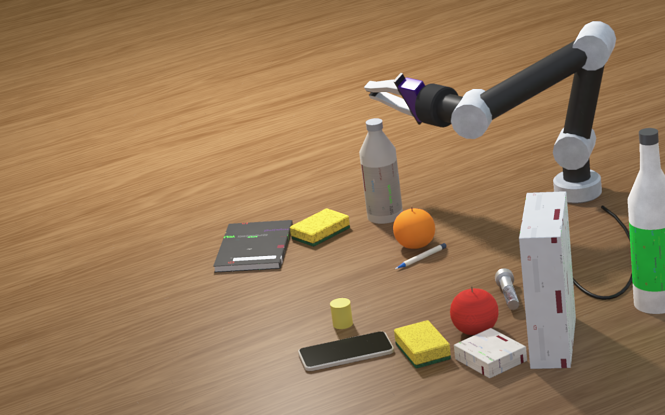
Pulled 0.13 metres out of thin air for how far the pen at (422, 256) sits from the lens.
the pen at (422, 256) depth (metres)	3.29
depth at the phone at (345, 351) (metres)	3.01
